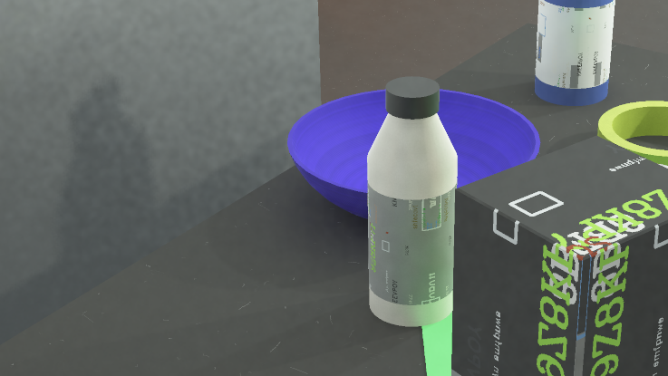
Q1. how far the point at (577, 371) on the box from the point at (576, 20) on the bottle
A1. 595 mm.

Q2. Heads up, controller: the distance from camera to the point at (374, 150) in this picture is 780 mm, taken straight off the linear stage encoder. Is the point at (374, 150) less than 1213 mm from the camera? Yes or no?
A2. Yes.

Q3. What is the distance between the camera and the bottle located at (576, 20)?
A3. 1058 mm.

